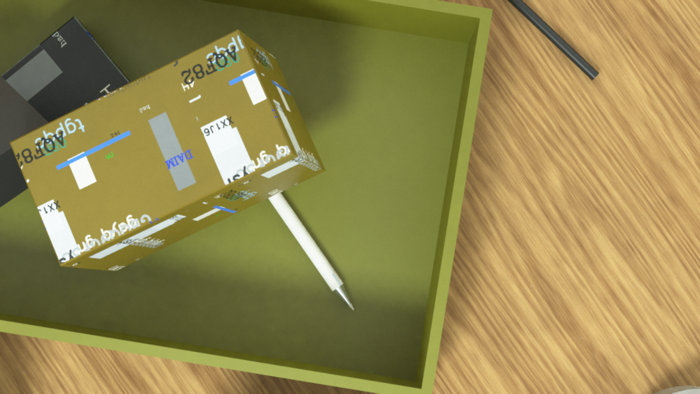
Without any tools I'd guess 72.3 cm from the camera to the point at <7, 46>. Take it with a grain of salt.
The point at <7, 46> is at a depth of 80.3 cm.
